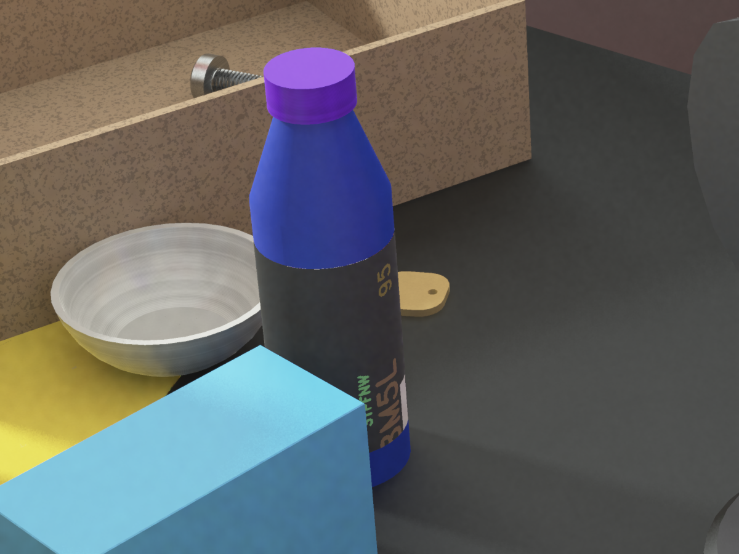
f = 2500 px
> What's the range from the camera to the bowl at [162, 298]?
Roughly 989 mm
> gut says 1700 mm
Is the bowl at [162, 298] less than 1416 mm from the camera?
Yes
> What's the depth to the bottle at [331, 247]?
Roughly 830 mm
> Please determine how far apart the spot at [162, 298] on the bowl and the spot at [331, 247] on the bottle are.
Roughly 174 mm
